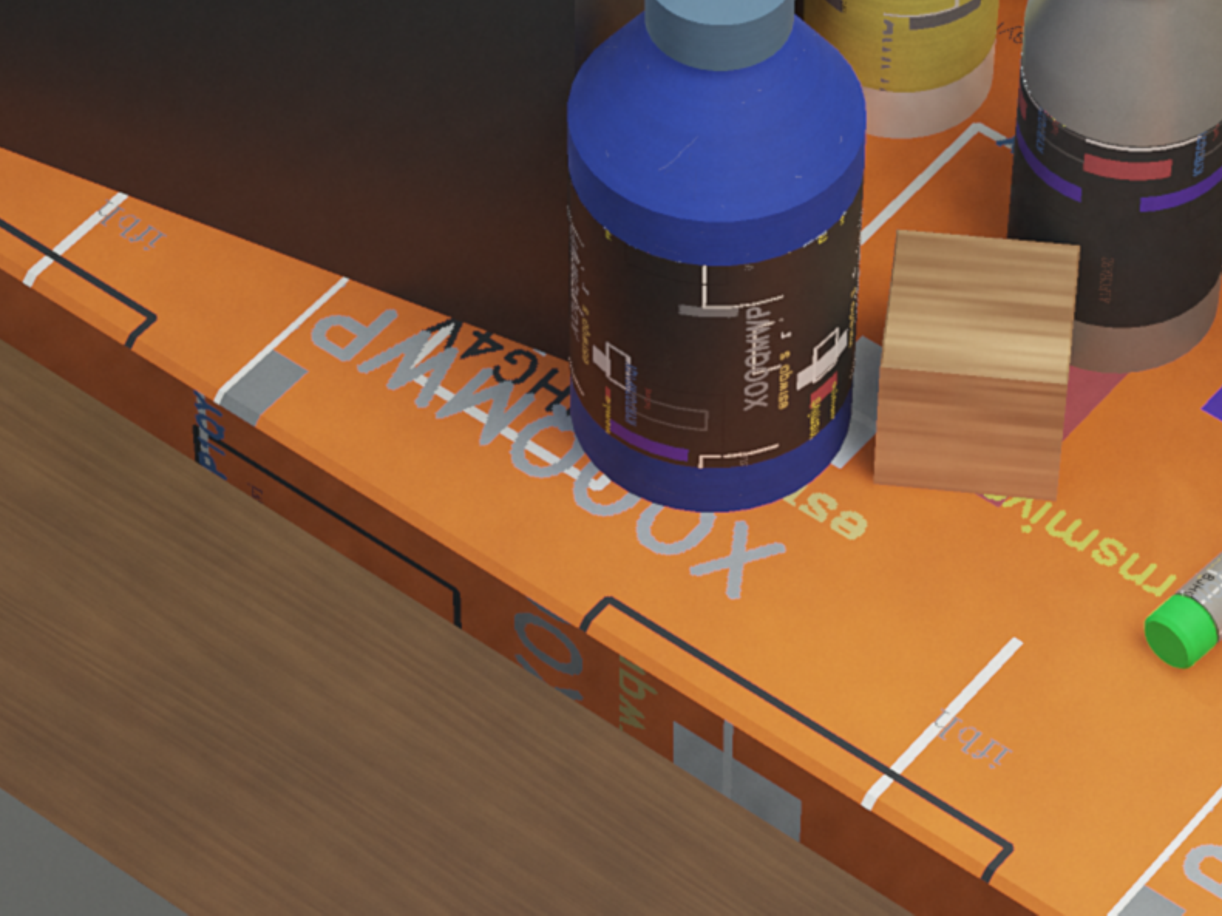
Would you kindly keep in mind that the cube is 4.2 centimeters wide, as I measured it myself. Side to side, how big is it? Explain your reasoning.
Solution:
Physical size = 4.2 cm (given)
So the width is 4.2 cm.
